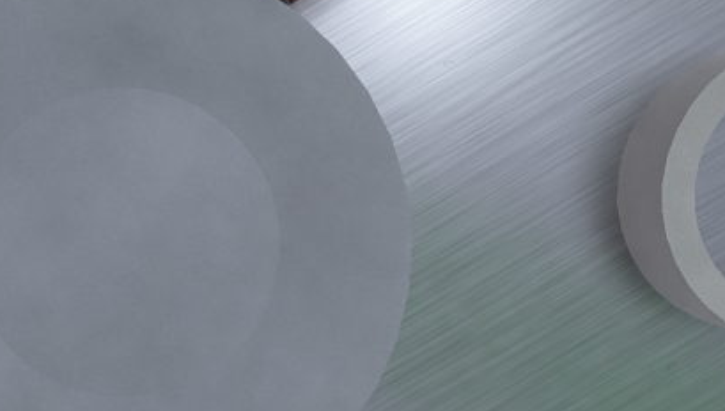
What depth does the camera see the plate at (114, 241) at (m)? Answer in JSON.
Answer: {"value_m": 0.211}
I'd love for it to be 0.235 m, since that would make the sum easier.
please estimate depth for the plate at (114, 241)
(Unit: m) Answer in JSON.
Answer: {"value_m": 0.211}
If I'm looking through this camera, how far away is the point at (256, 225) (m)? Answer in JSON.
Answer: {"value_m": 0.22}
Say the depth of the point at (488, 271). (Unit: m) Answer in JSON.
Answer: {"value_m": 0.241}
